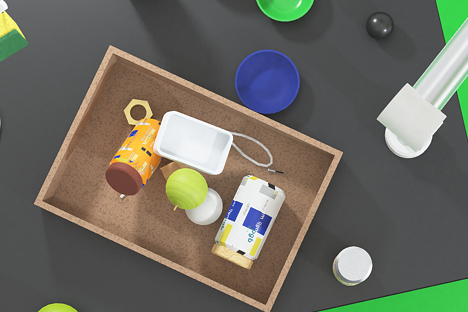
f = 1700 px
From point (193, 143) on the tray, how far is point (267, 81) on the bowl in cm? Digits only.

16

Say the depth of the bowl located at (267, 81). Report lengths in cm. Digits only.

258

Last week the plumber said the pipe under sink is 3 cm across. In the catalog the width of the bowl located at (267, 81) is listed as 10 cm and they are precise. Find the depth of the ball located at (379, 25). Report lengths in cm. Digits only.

264

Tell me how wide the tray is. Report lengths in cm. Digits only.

7

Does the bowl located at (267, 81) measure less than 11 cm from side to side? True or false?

true

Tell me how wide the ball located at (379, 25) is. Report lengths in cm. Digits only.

4

